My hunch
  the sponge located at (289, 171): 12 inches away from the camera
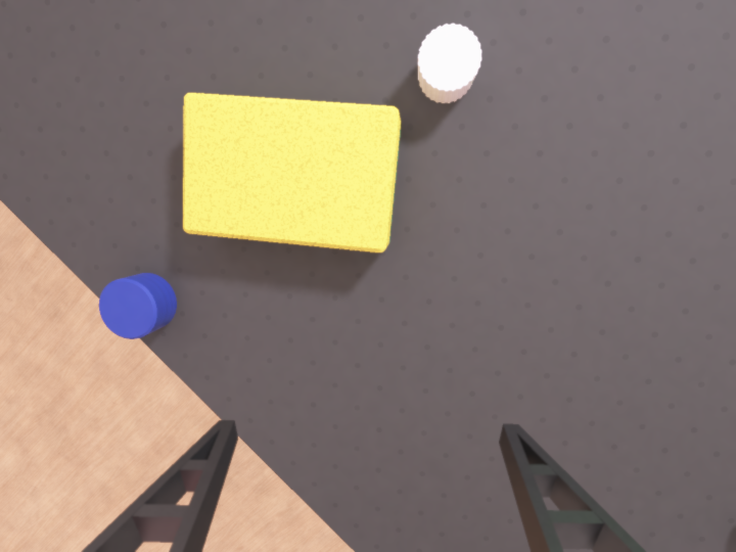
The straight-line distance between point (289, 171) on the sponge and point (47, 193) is 6 inches.
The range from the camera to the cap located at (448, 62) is 7.2 inches.
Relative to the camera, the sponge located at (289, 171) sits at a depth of 7.6 inches.
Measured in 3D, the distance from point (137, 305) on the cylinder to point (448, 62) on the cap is 7.6 inches.
